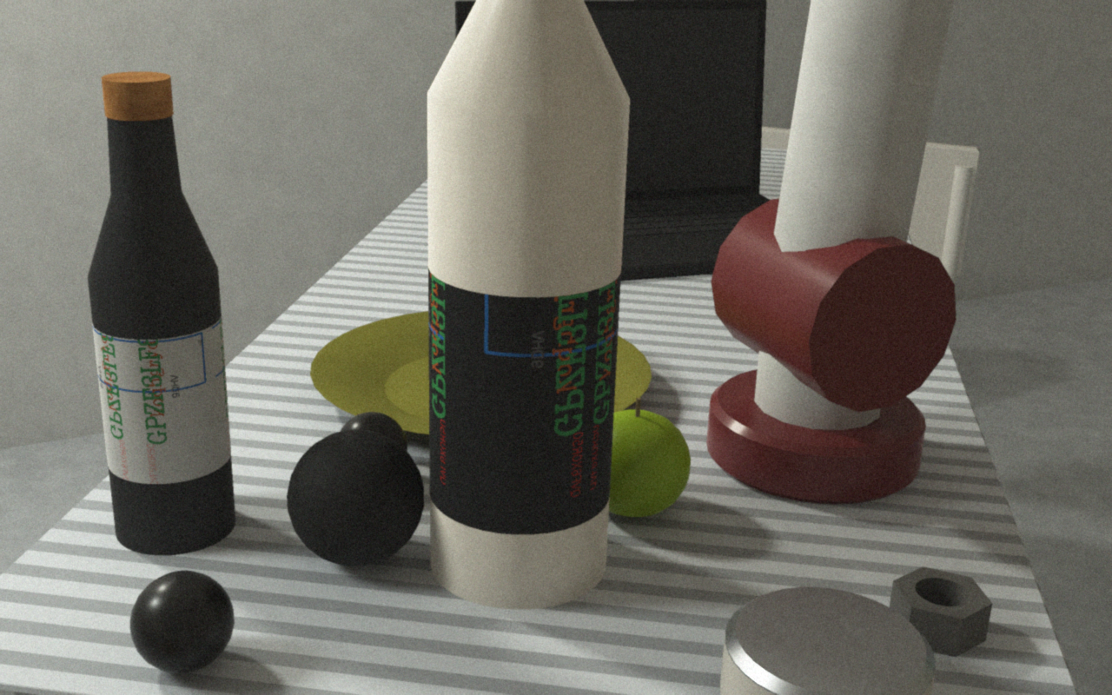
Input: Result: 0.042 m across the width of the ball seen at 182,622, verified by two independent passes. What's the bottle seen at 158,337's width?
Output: 0.058 m
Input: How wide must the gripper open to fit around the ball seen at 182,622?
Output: 0.042 m
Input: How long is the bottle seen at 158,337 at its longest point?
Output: 0.235 m end to end.
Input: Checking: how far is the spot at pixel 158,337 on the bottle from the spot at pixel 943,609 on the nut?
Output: Straight line: 0.381 m.
